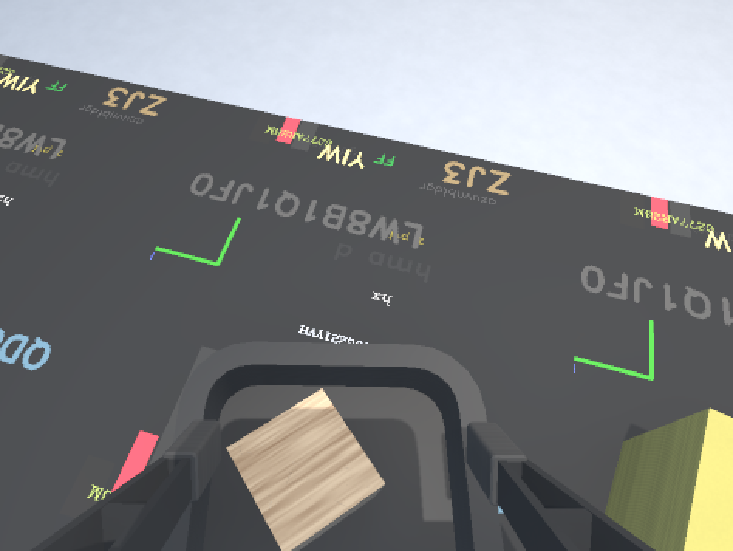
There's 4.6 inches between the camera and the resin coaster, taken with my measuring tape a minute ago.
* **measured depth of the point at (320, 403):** 5.4 inches.
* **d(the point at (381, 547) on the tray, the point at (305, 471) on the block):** 1.7 inches.
